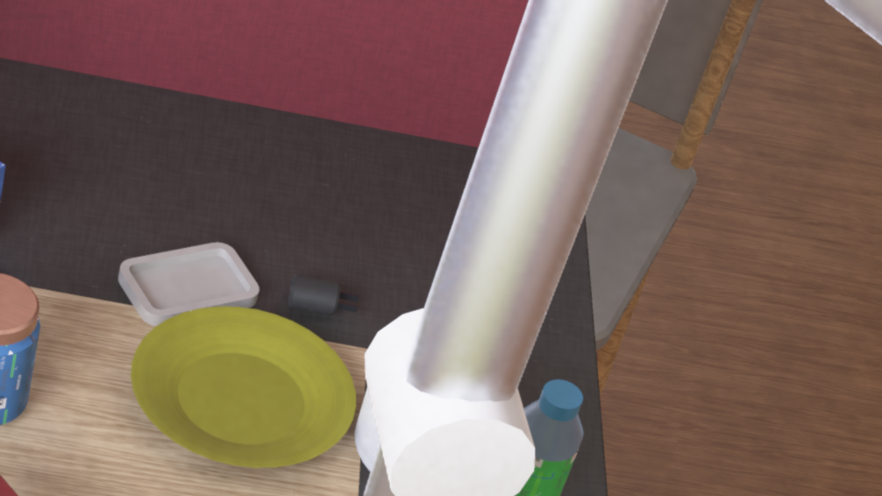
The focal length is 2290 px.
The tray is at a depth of 1.81 meters.
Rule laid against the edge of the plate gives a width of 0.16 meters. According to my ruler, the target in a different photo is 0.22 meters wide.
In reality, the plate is 0.16 meters wide.
